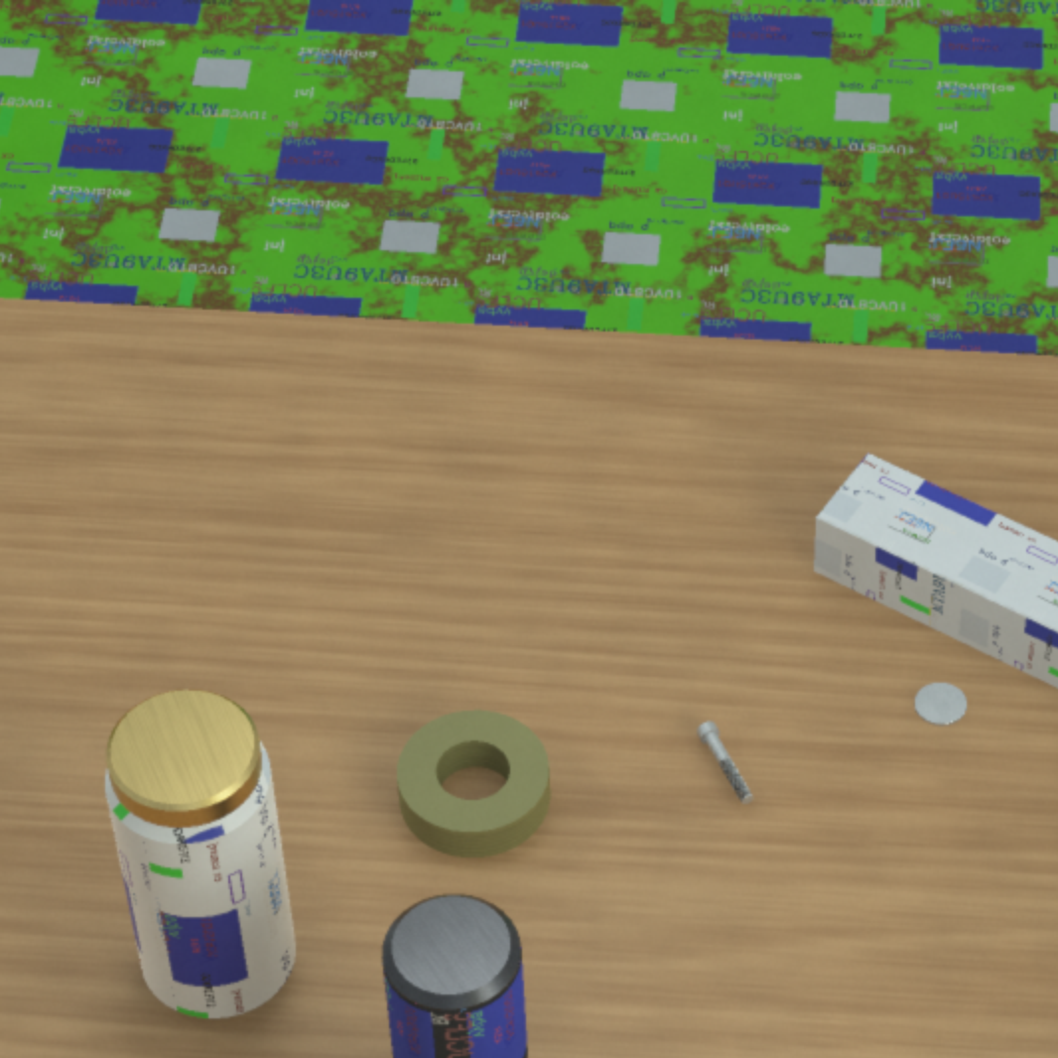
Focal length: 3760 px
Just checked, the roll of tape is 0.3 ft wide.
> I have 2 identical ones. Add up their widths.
That would be 0.6 ft.
